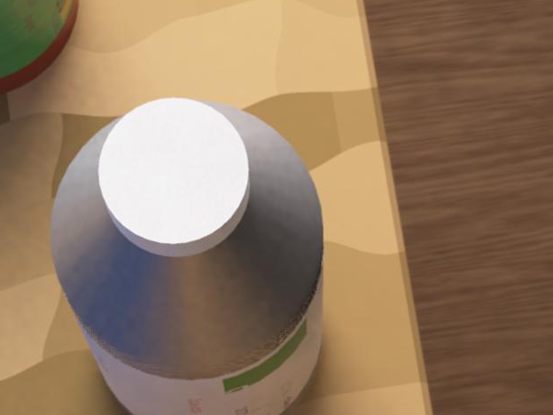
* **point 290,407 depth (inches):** 27.7
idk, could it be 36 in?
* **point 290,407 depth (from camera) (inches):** 27.7
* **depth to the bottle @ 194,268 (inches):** 21.9
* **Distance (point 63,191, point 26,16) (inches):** 4.3
